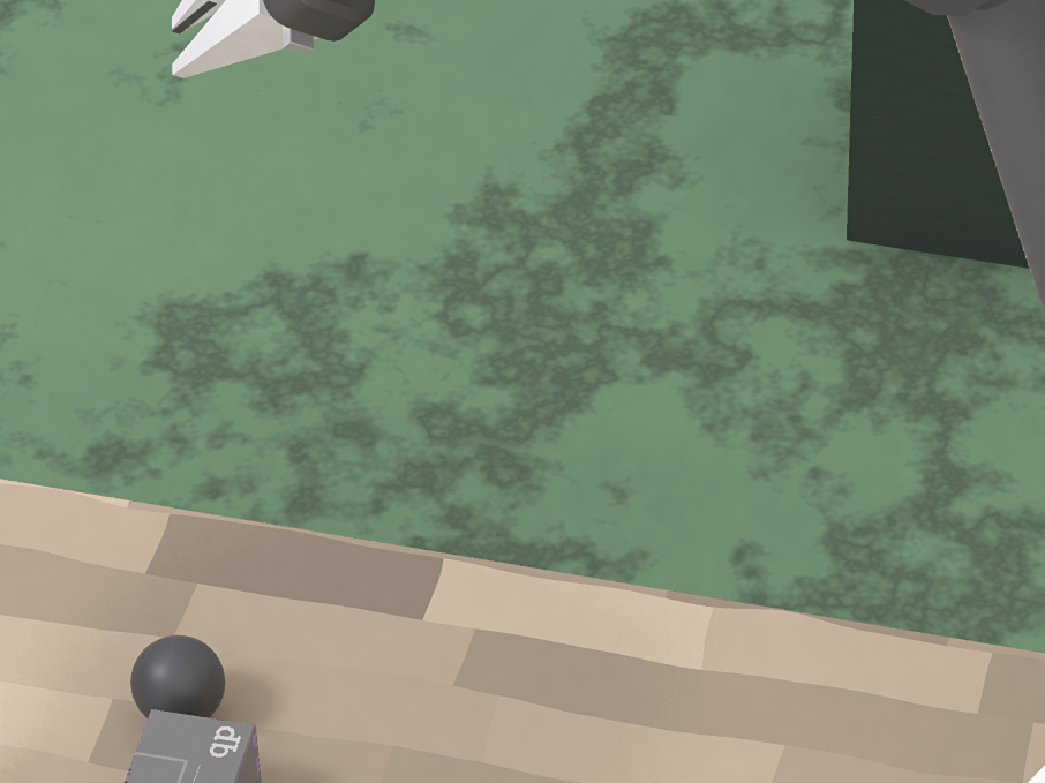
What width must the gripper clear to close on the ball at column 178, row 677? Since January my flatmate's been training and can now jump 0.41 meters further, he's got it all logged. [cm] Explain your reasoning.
Depth ≈ 205.6 cm
Edge pixels: (132, 676), (224, 676)
Apparent size = 224 - 132 = 92 px
Focal length ≈ 4910 px
Actual size = depth * apparent size / focal length = 205.6 * 92 / 4910 = 3.9 cm
